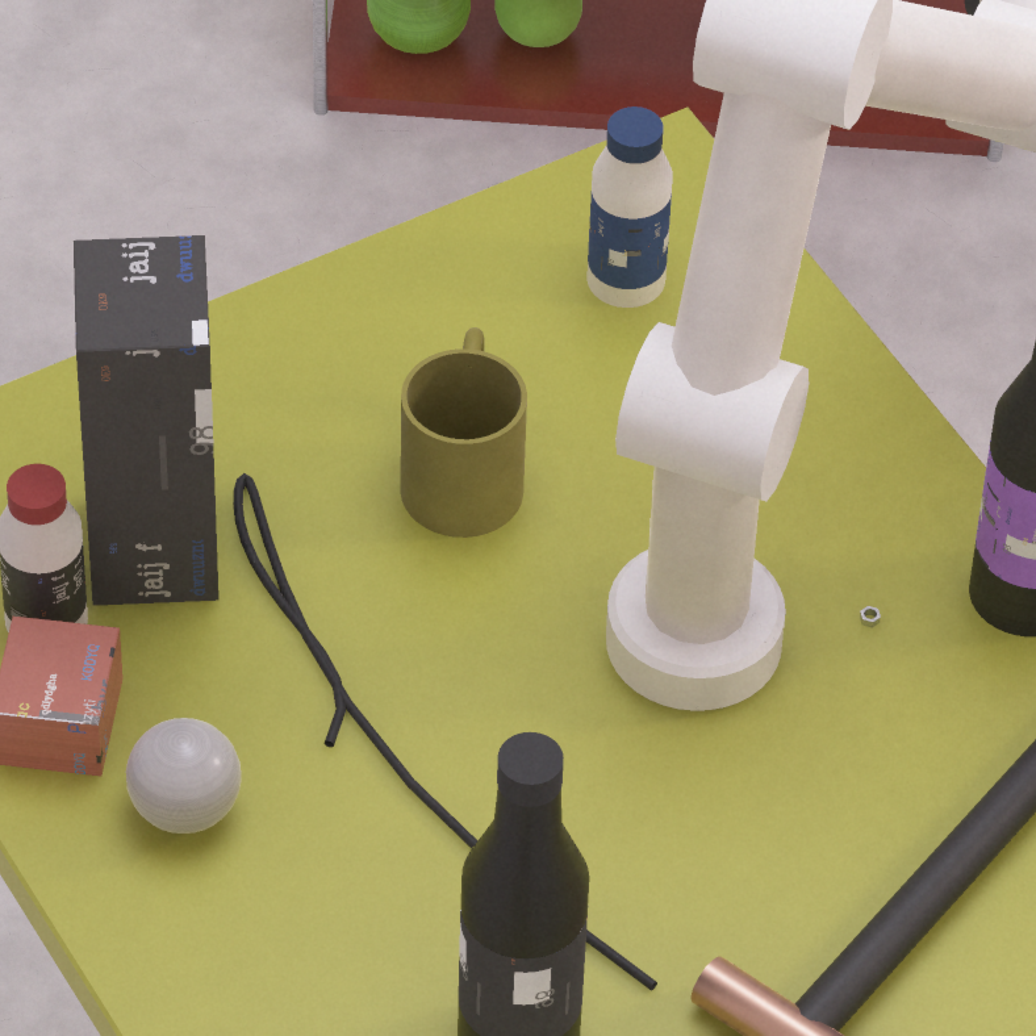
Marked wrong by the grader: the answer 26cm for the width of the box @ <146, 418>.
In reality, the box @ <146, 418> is 7cm wide.
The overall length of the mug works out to 11cm.
